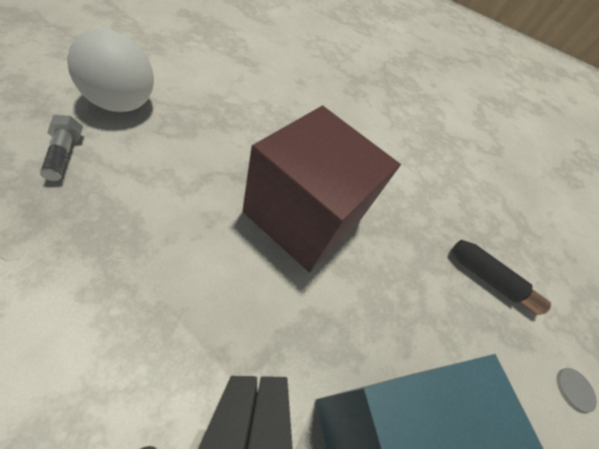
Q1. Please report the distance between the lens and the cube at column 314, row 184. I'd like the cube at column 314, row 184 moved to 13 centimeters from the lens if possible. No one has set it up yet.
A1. 11.8 centimeters

